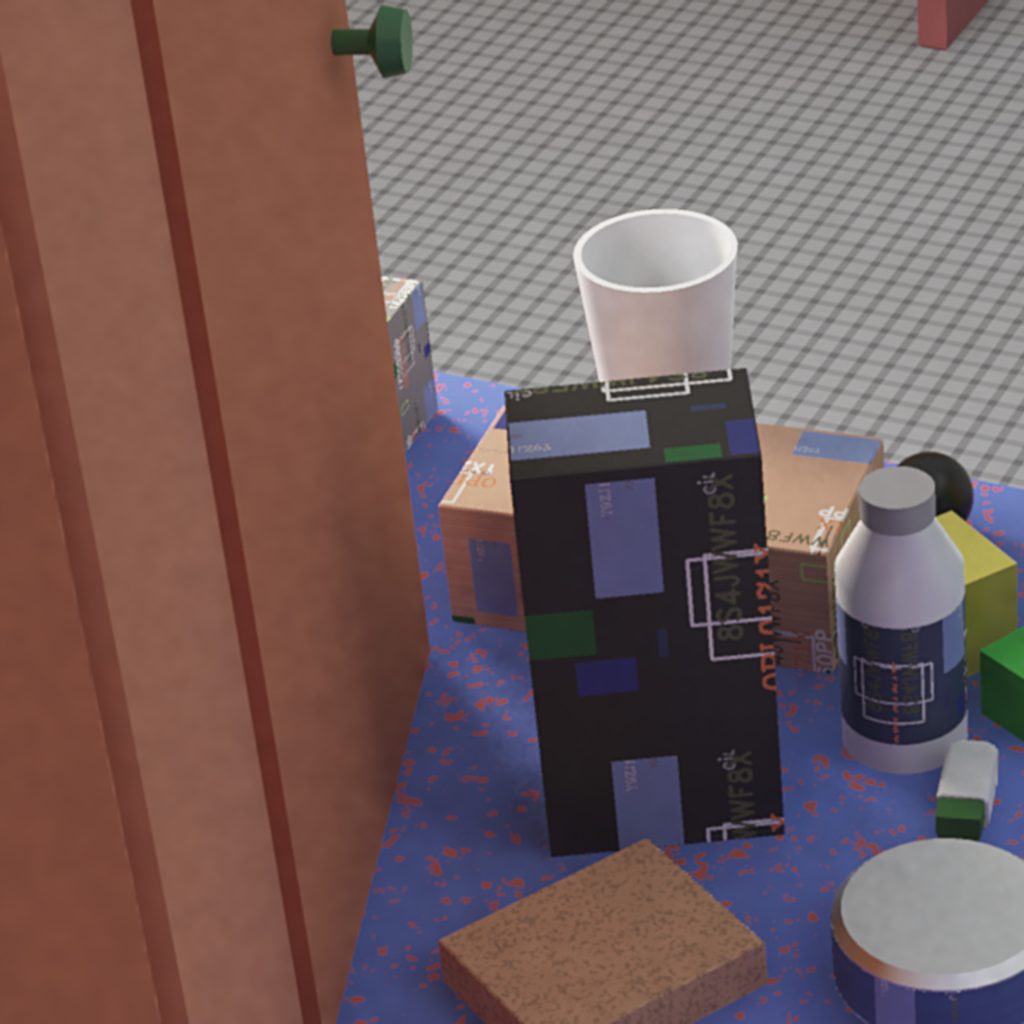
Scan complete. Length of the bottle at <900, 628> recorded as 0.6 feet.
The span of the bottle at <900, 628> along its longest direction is 0.6 feet.
